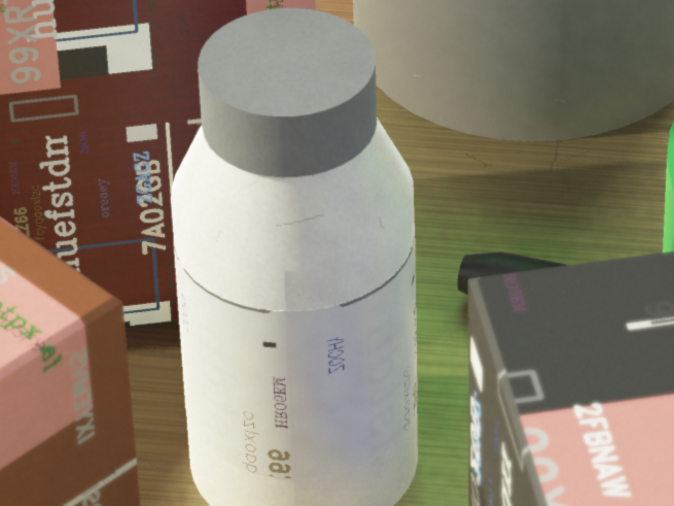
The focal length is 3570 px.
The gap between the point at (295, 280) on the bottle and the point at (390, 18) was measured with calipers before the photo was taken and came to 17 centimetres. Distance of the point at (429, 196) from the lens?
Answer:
About 90.6 centimetres.
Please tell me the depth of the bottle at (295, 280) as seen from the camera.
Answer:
About 76.4 centimetres.
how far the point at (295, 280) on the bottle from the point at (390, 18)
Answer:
17 centimetres.
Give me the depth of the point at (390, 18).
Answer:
About 91.9 centimetres.
